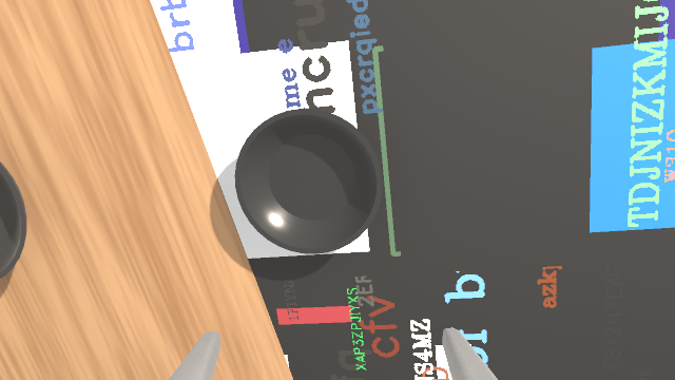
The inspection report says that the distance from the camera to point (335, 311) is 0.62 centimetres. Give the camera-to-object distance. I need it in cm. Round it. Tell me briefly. Roughly 30 centimetres. The 0.62 centimetres figure must have the wrong number or unit.
